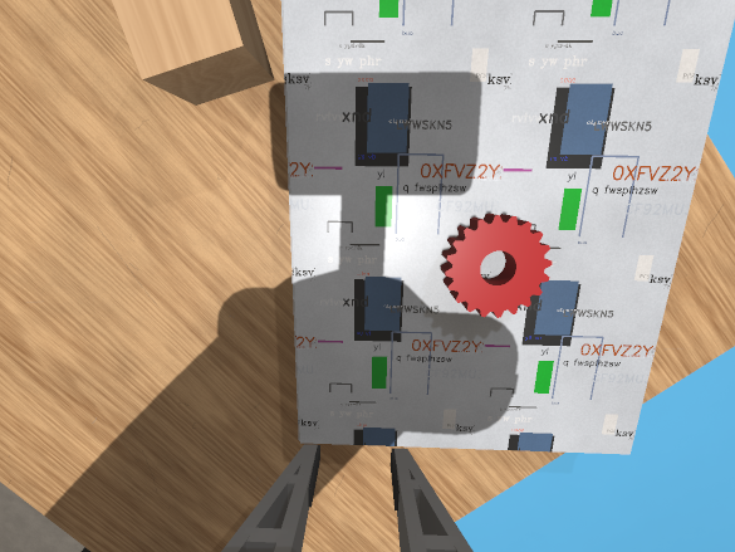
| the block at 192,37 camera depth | 113 mm |
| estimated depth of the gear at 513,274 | 132 mm |
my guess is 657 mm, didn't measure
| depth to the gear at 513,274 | 132 mm |
